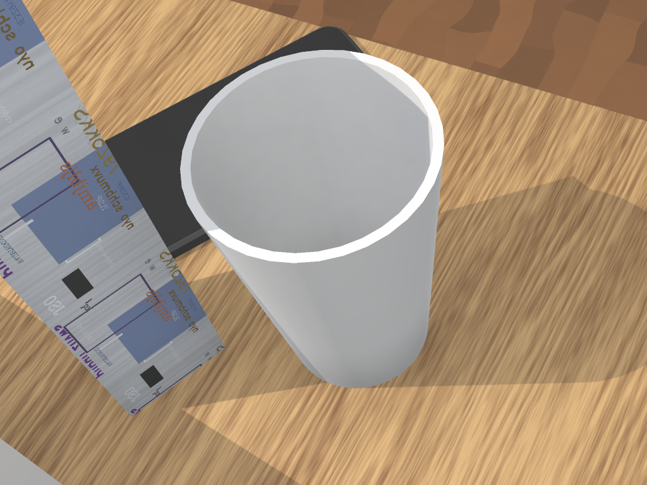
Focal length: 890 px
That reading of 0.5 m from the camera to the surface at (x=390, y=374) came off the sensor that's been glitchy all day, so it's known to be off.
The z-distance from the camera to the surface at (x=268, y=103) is 0.28 m.
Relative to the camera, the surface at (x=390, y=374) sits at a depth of 0.32 m.
